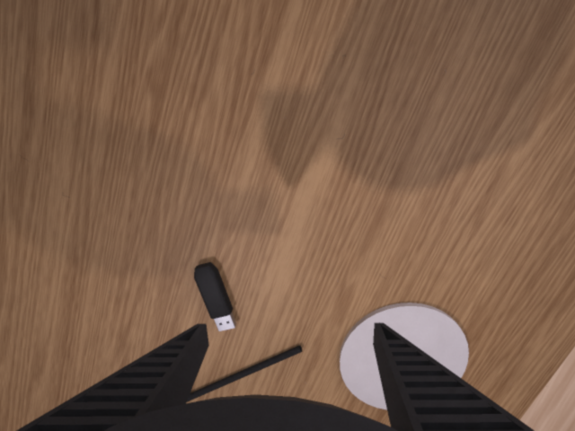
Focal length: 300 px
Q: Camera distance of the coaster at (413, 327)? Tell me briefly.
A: About 205 mm from the camera.
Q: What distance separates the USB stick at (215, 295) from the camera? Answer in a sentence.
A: The depth is 203 mm.
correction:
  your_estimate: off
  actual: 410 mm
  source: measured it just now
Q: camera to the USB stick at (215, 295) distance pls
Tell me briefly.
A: According to the information above, 410 mm.
